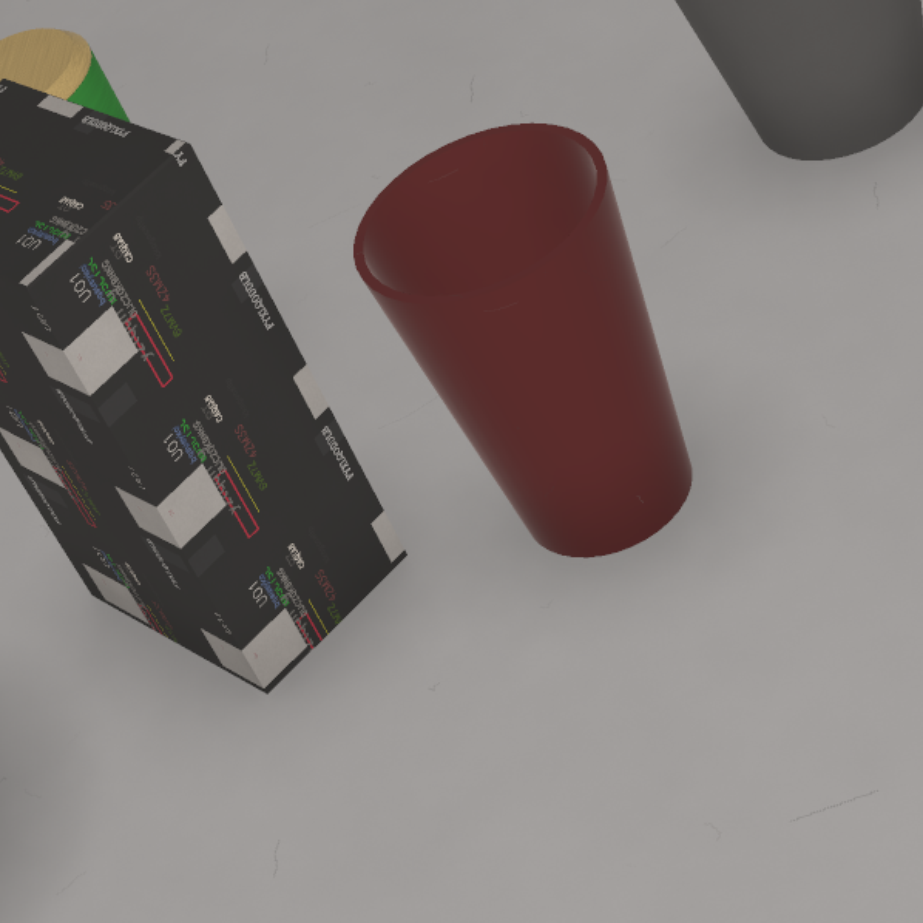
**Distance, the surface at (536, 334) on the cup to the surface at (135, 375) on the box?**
109 mm.

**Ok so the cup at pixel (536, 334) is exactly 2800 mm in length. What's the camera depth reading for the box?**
811 mm.

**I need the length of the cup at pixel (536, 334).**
2800 mm can't be right. It looks like about 126 mm.

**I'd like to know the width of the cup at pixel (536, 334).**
63 mm.

